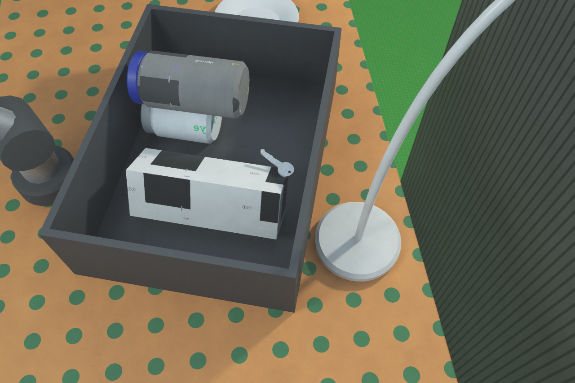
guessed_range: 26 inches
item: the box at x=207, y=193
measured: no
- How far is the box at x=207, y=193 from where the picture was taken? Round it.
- ~27 inches
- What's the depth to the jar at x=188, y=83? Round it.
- ~27 inches
